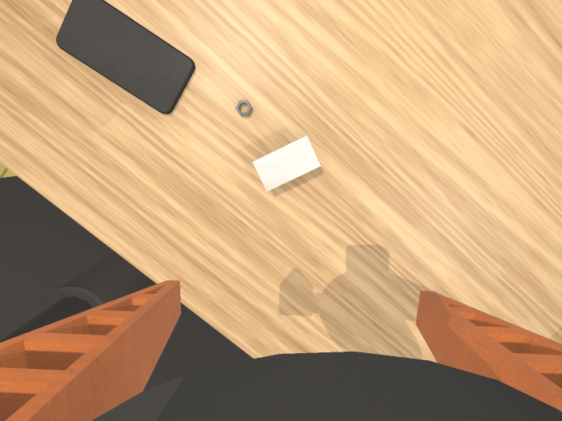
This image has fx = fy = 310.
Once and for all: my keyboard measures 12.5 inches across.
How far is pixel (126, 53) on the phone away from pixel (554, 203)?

about 20.7 inches

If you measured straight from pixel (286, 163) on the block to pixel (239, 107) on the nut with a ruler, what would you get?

about 3.4 inches

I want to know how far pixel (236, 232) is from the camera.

about 15.4 inches

